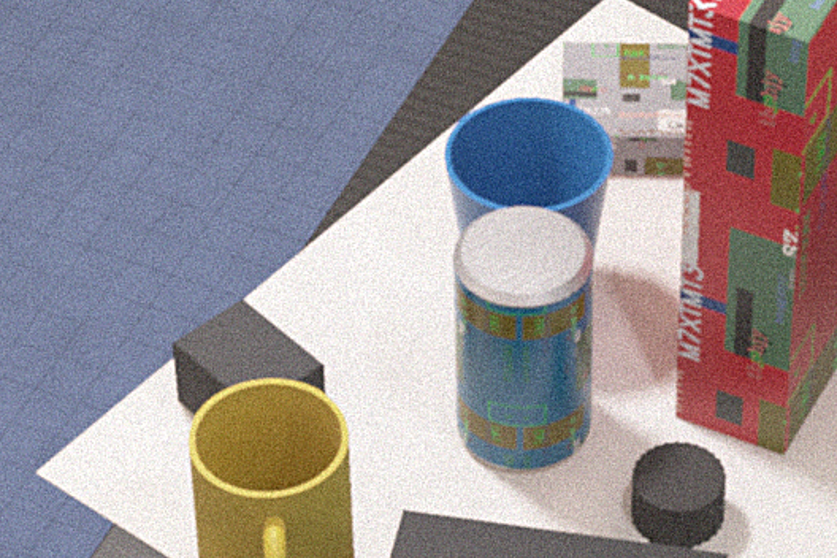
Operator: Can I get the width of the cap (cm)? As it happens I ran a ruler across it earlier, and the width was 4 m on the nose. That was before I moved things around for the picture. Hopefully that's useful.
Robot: That 4 m doesn't fit this picture. I'd estimate 4 cm.
